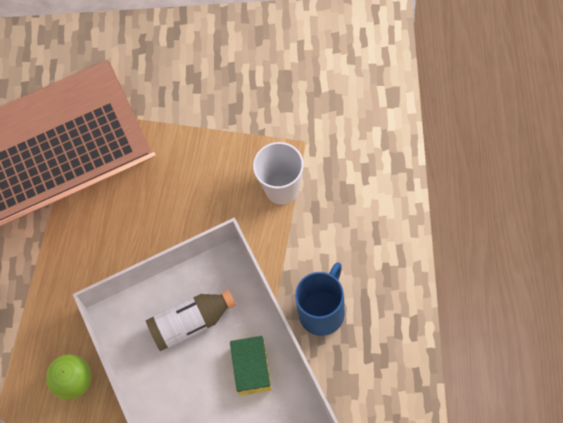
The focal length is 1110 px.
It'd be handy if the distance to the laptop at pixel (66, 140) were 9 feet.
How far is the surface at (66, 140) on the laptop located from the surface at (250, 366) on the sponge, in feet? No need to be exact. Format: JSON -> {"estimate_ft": 2}
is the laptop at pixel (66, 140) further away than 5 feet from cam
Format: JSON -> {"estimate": true}
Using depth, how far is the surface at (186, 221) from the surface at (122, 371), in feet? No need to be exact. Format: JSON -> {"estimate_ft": 1}
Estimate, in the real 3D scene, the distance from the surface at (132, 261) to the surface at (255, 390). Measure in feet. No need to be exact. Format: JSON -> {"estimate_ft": 1}
